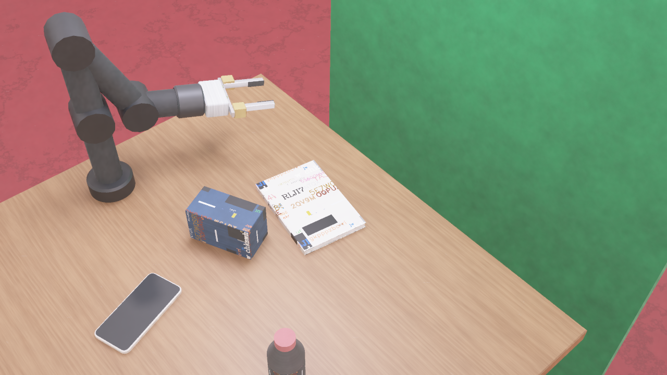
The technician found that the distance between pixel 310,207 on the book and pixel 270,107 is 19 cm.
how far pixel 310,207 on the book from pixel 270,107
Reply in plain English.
It comes to 19 cm.

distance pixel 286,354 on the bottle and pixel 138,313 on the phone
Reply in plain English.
It comes to 29 cm.

